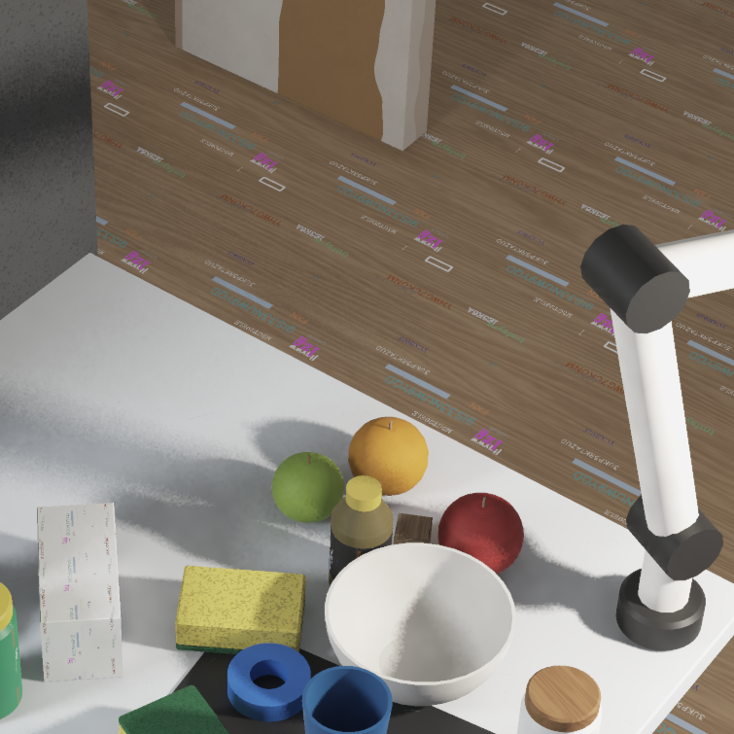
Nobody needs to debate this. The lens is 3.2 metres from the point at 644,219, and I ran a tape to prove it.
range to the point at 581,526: 1.9 metres
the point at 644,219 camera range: 3.2 metres
